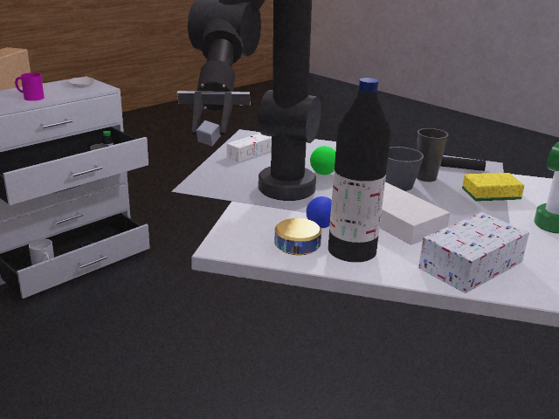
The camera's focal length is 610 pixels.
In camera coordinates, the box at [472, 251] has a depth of 997 mm.
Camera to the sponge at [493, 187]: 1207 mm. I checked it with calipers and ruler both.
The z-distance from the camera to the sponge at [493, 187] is 1207 mm.
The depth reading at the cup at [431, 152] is 1260 mm.
